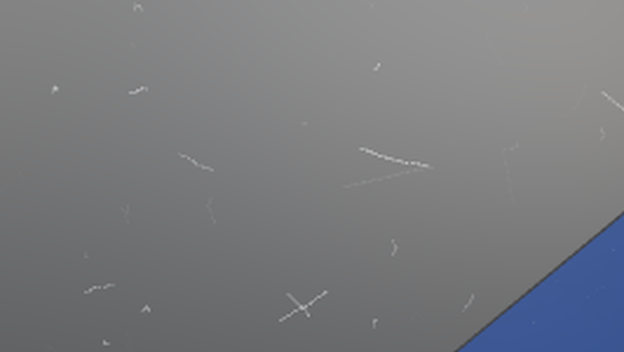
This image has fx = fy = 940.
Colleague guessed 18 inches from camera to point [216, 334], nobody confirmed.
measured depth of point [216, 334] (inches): 15
